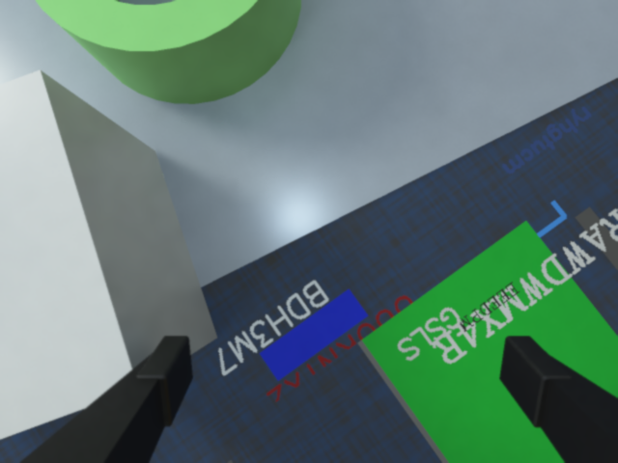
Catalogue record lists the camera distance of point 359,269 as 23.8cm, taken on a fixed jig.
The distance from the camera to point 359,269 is 23.8cm.
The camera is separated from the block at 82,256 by 14cm.
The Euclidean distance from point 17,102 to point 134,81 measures 9.2cm.
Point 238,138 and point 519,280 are 19.1cm apart.
